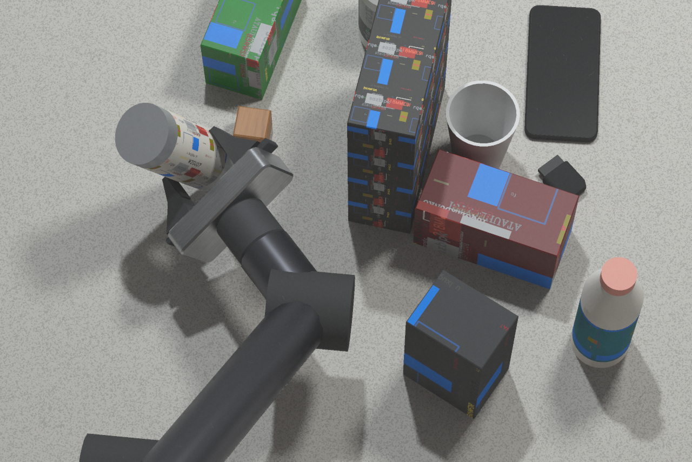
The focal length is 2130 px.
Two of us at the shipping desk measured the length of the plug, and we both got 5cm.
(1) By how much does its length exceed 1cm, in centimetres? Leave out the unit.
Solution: 4
